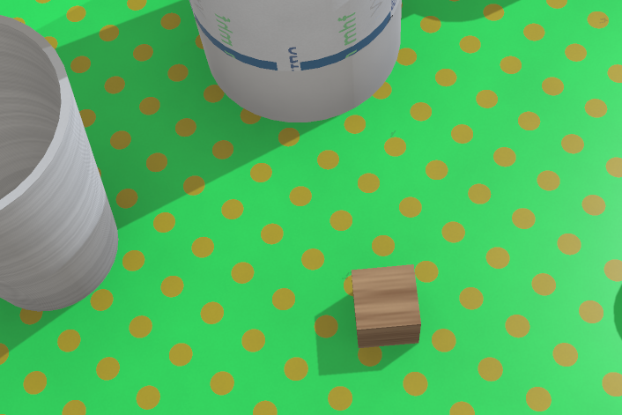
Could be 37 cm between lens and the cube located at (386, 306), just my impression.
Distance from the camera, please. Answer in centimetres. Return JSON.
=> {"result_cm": 34.3}
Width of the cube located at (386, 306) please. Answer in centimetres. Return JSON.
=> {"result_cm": 2.3}
